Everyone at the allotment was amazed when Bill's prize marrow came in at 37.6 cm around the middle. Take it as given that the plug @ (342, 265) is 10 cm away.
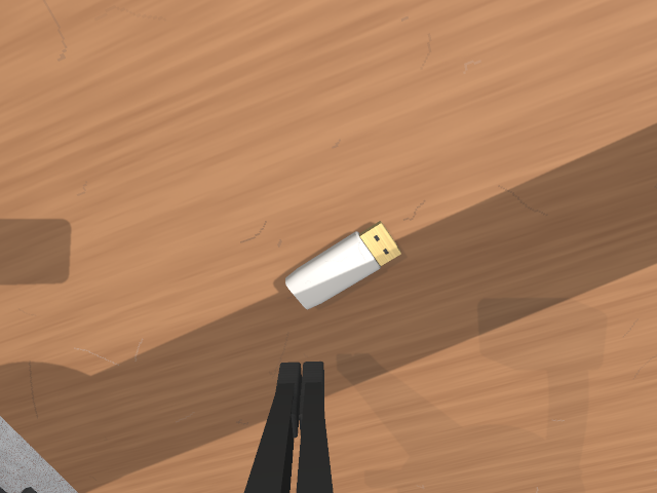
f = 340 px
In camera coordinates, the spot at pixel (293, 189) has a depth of 9.8 cm.
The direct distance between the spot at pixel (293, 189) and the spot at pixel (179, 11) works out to 4.9 cm.
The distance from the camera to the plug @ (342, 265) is 10 cm.
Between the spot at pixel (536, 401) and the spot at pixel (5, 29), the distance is 19.6 cm.
